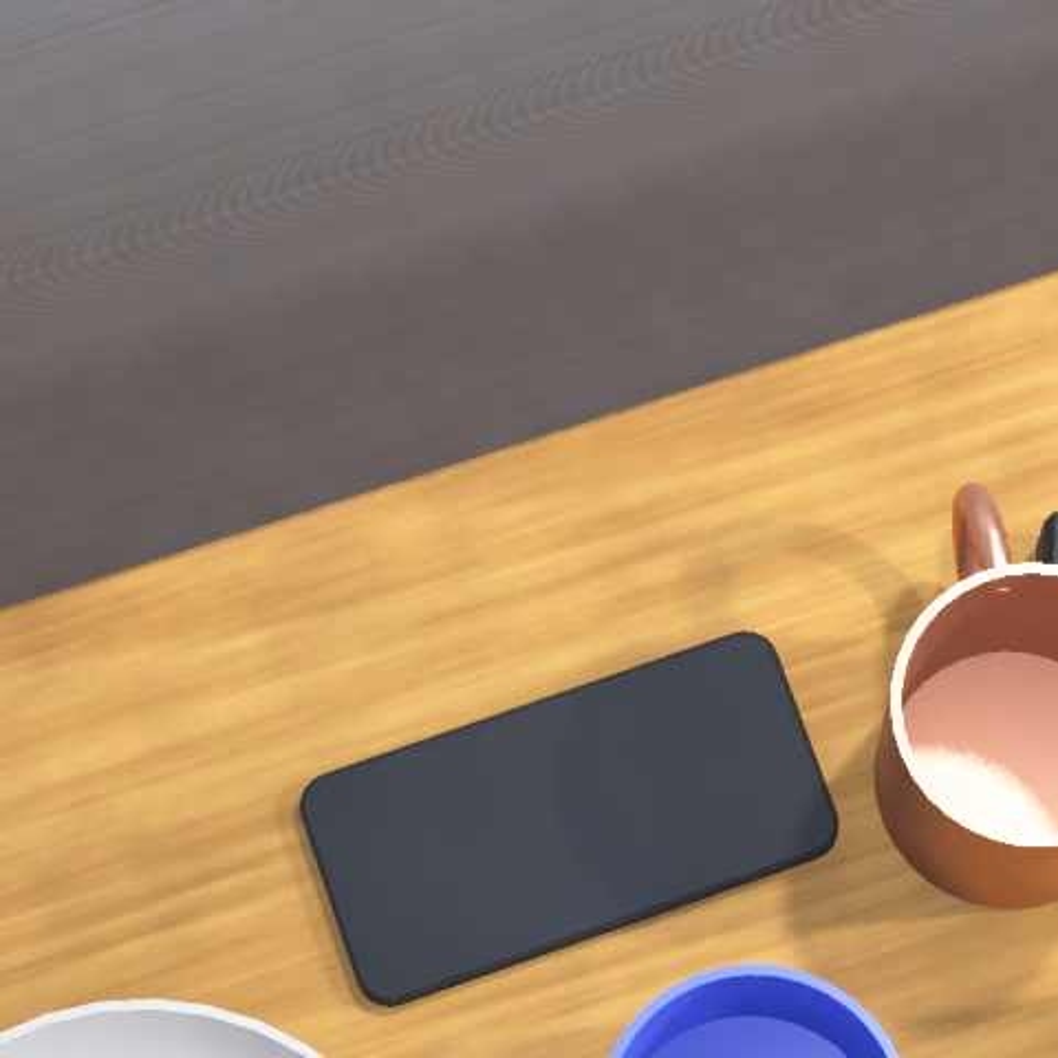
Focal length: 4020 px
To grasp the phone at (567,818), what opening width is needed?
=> In reality, the phone at (567,818) is 0.07 m wide.
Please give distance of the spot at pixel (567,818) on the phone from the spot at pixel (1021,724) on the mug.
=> The vector from the spot at pixel (567,818) on the phone to the spot at pixel (1021,724) on the mug has a length of 0.14 m.
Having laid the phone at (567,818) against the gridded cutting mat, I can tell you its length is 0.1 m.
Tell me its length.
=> The longest visible dimension of the phone at (567,818) is 0.1 m.
